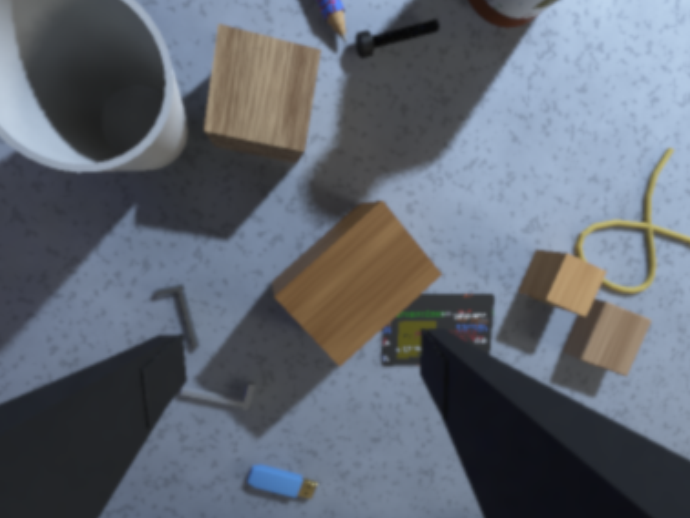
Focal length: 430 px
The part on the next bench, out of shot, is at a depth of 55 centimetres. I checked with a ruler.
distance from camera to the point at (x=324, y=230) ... 29.6 centimetres
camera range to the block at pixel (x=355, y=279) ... 24.2 centimetres
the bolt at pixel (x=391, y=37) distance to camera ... 28.1 centimetres
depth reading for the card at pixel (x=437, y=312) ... 31.7 centimetres
